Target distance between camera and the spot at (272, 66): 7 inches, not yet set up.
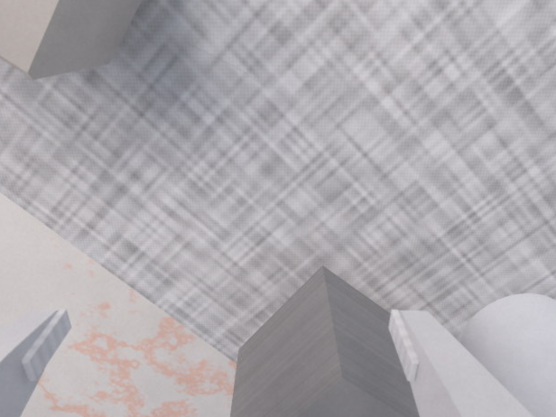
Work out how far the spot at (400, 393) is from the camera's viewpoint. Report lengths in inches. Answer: 5 inches
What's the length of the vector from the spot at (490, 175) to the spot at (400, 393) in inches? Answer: 3 inches
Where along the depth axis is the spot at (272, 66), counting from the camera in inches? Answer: 5 inches
